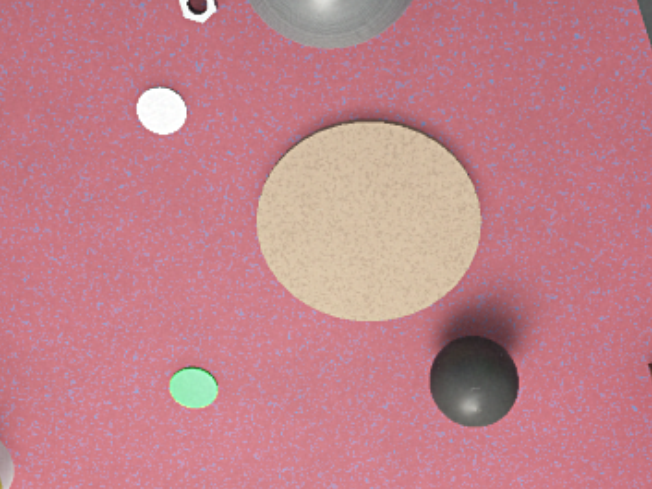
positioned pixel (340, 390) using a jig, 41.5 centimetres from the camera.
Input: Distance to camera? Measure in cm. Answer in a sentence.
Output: It's 41.5 centimetres, as stated.
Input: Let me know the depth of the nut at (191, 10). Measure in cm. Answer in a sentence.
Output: That's 33 centimetres.
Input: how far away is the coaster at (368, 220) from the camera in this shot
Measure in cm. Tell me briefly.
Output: Depth: 36.9 centimetres.
